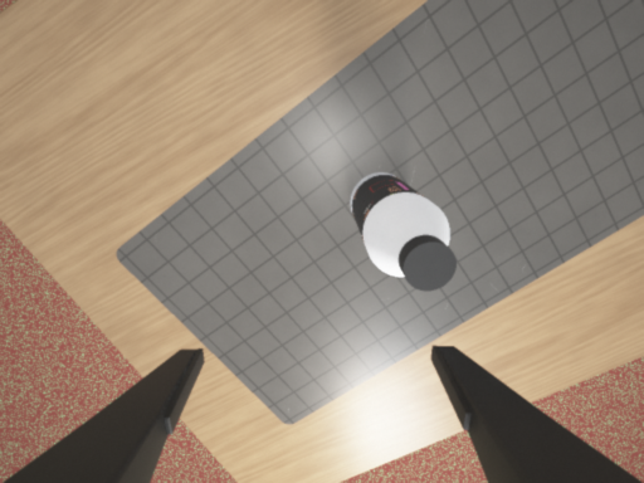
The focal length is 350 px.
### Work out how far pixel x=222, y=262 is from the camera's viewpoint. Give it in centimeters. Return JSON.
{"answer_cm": 37}

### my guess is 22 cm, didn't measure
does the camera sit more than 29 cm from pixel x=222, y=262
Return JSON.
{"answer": true}

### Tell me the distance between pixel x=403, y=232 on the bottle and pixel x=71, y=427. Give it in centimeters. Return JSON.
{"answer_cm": 171}

